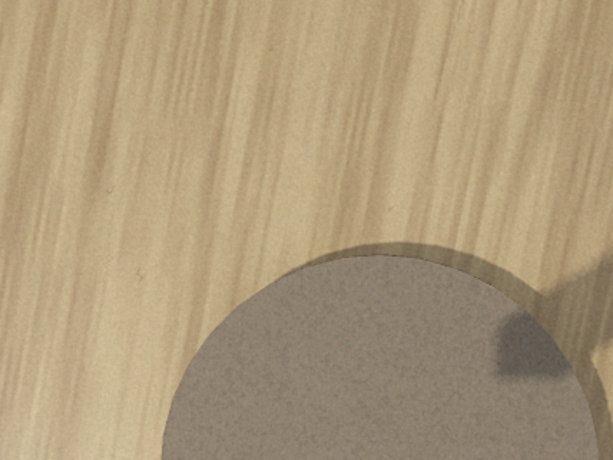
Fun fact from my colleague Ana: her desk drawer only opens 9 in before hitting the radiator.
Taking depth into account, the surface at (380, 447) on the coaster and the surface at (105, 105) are 4 in apart.
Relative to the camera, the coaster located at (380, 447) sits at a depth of 7 in.
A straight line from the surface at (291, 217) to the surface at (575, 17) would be 3 in long.
